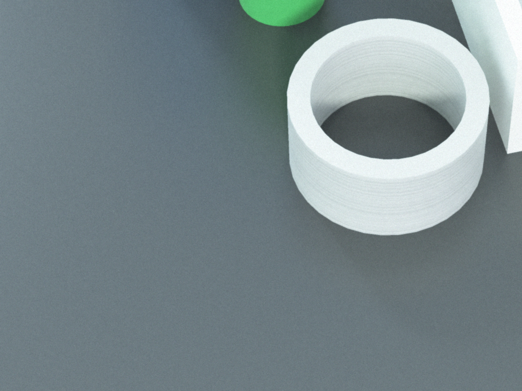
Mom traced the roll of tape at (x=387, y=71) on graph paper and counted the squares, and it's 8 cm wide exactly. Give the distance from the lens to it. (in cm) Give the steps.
Physical size ≈ 8.0 cm (from the question)
Edge pixels: (288, 126), (486, 126)
Apparent size = 486 - 288 = 198 px
Focal length ≈ 1970 px
Depth = focal length * physical size / apparent size = 1970 * 8.0 / 198 = 79.6 cm
